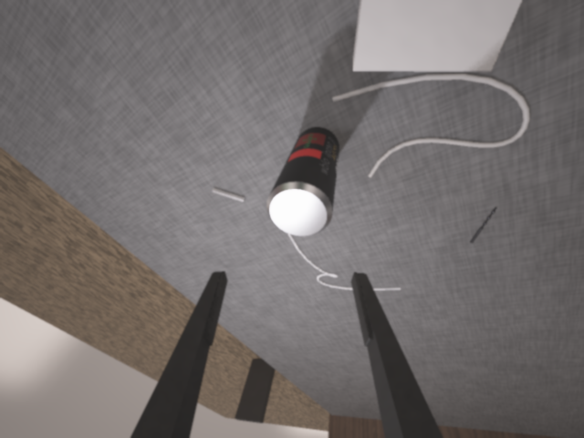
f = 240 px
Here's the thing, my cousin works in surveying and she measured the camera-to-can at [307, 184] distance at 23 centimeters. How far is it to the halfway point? 11.5 centimeters
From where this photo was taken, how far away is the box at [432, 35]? 18.5 centimeters
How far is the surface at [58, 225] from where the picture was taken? 218.4 centimeters
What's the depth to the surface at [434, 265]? 49.6 centimeters
